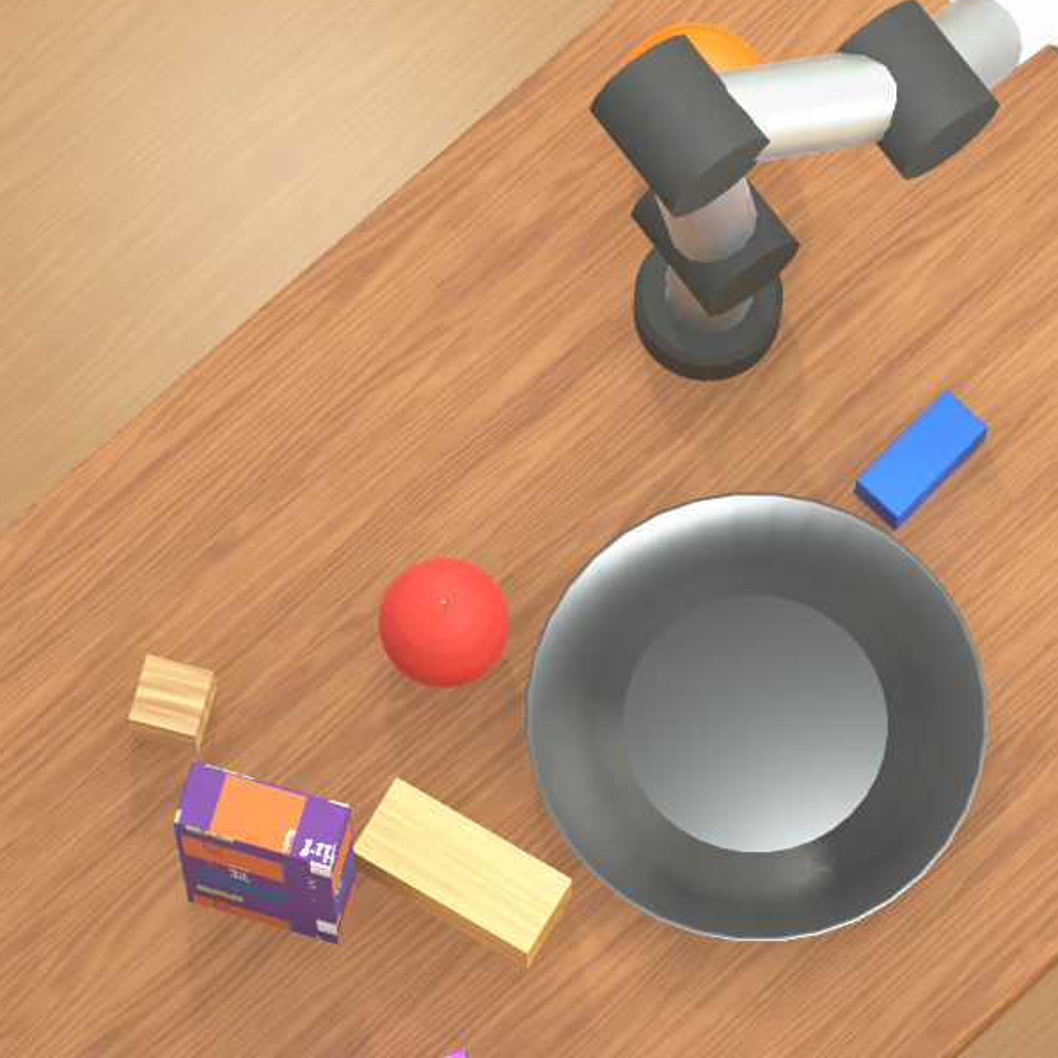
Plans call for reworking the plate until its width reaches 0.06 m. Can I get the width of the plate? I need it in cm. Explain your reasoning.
Depth ≈ 344.6 cm
Endpoints: (526, 716), (986, 716)
Size in pixels = 986 - 526 = 460 px
Focal length ≈ 6640 px
Physical size = depth · size in pixels / focal length = 344.6 · 460 / 6640 = 23.9 cm
